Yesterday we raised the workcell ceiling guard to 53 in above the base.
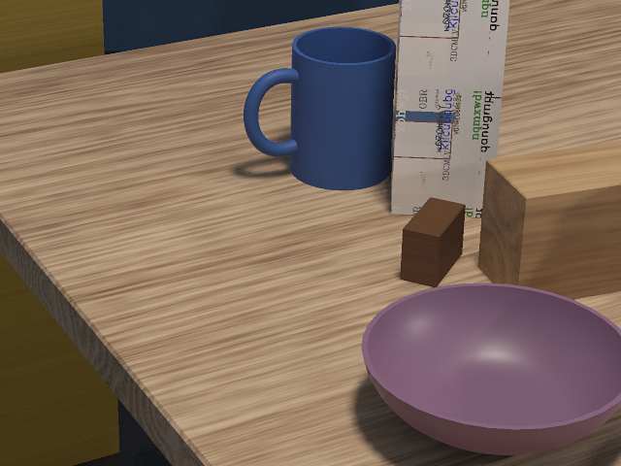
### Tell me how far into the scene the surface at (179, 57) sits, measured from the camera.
52.4 in

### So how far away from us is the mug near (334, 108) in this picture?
43.3 in

